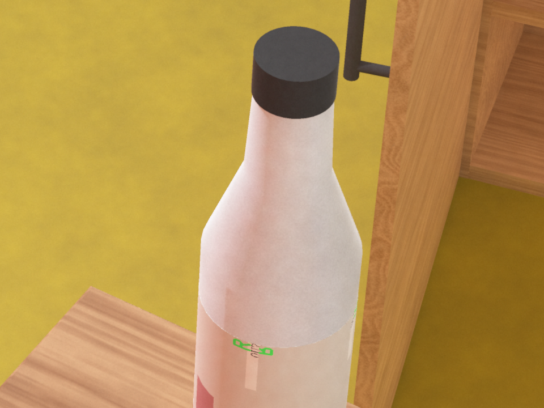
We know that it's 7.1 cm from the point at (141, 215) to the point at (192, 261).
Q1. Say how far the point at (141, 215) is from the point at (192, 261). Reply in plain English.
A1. It's 7.1 cm.

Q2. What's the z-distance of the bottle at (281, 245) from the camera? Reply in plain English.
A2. It's 93.7 cm away.

